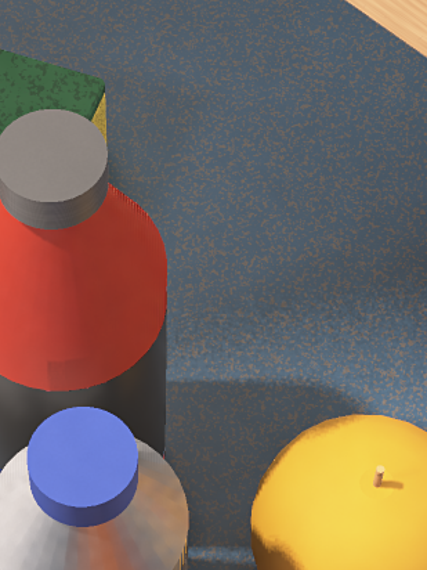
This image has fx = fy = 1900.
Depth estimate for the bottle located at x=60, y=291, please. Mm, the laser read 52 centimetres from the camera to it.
The camera is 52 centimetres from the bottle located at x=60, y=291.

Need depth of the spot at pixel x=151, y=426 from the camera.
60 centimetres.

